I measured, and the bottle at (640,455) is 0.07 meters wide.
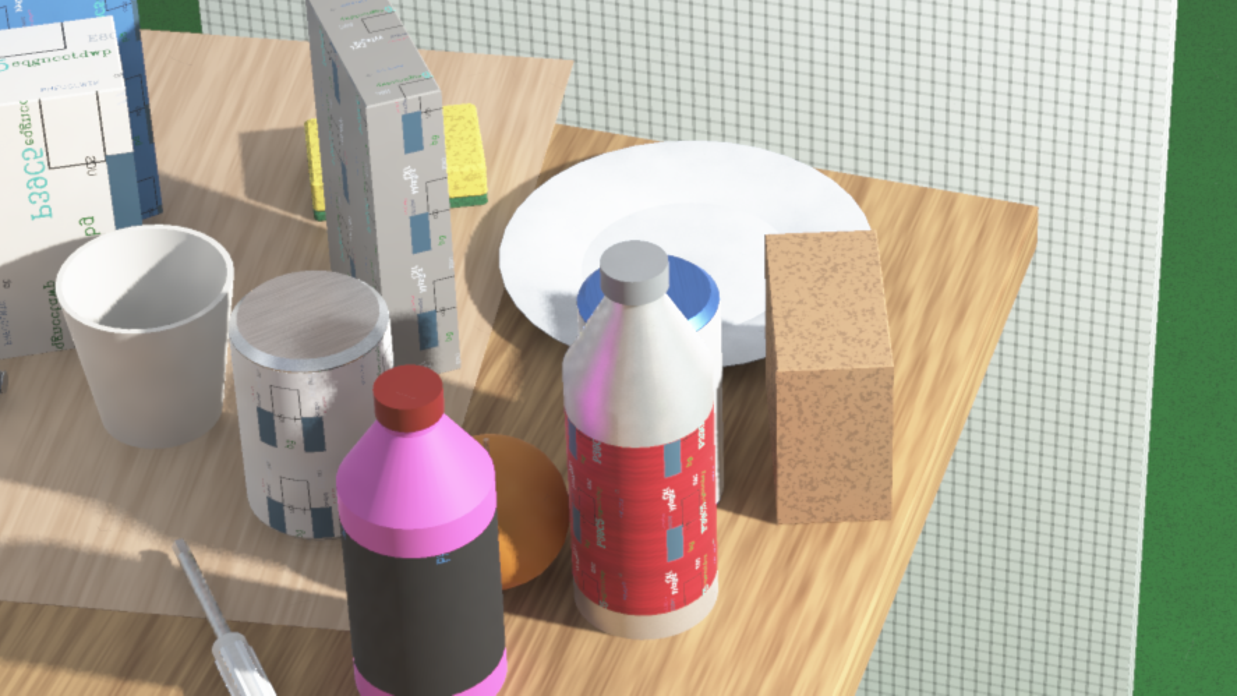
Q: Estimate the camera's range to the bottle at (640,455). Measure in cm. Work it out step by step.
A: Physical size ≈ 7.0 cm, as given
Opposite edges: (567, 443), (714, 436)
Size in the image = √((714 - 567)² + (443 - 436)²) = 147 px
Focal length ≈ 3940 px
Distance from the camera = focal length · physical size / size in the image = 3940 · 7.0 / 147 = 187.6 cm
